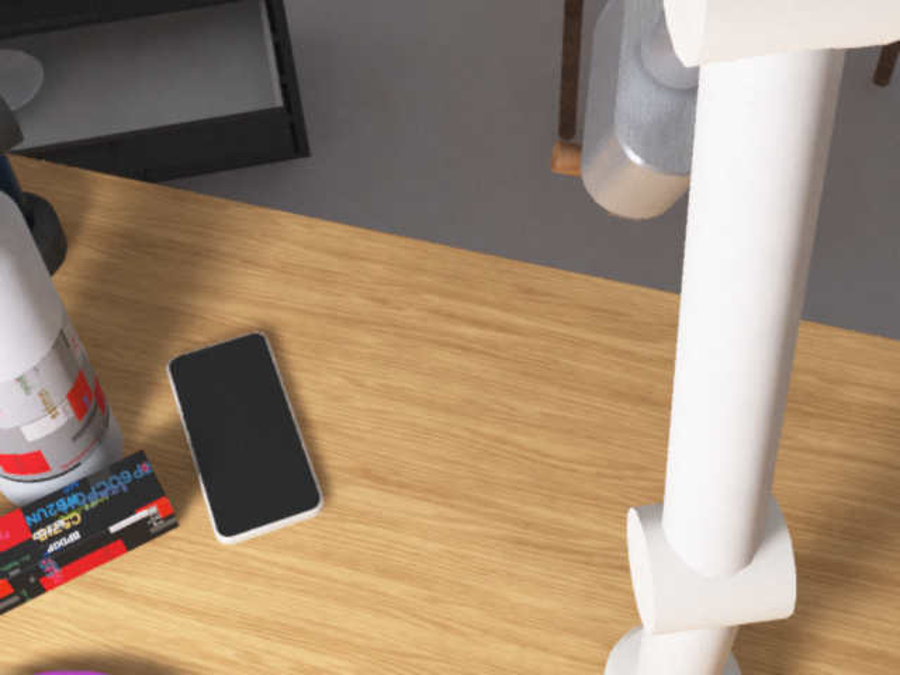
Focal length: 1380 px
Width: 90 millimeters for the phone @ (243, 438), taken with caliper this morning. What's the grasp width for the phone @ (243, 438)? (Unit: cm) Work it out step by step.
Physical span = 9.0 cm (given)
No estimate is needed, so the answer is 9.0 cm.
